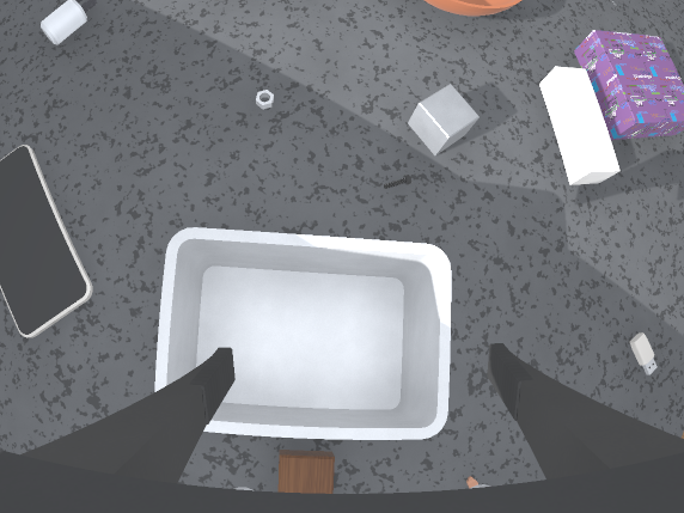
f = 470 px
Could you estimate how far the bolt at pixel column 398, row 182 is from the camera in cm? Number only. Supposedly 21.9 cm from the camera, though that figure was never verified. 34.3
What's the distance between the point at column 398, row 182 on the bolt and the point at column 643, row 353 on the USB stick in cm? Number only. 25.7
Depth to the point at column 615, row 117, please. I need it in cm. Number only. 37.2
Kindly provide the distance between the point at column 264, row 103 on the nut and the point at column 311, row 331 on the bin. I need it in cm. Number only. 17.5
